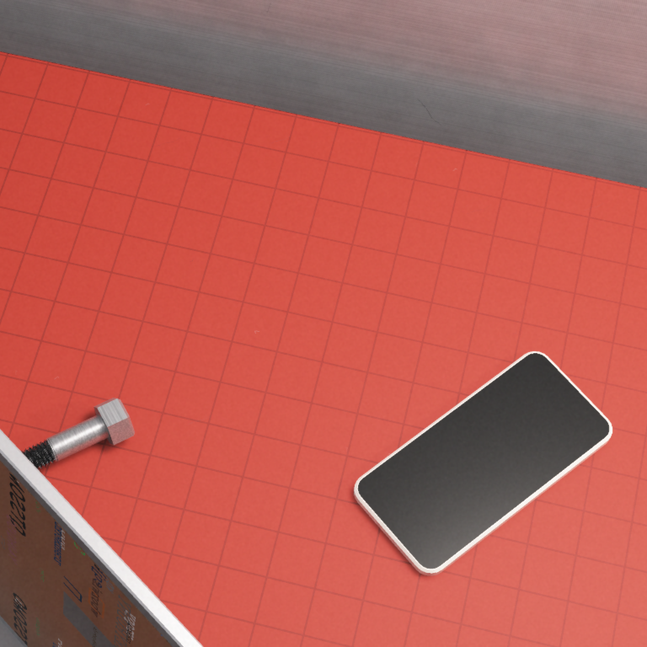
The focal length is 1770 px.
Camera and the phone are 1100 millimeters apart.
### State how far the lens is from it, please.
1100 millimeters.

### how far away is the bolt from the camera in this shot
1096 millimeters from the camera.

